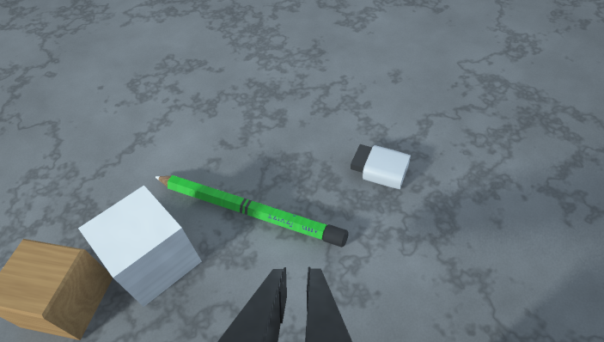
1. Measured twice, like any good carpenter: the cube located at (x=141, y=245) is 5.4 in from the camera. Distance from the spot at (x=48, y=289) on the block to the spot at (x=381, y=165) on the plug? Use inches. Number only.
4.9
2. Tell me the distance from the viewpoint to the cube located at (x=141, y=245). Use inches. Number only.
5.4
